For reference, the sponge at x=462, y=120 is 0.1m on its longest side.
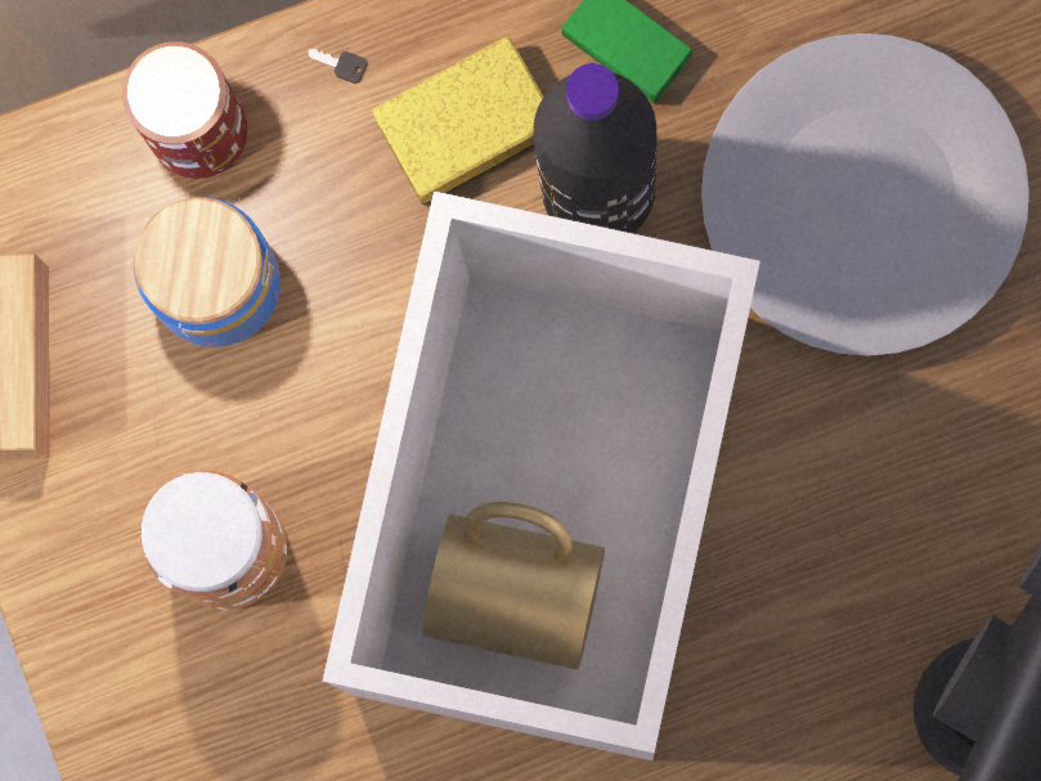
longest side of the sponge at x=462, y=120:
0.1m
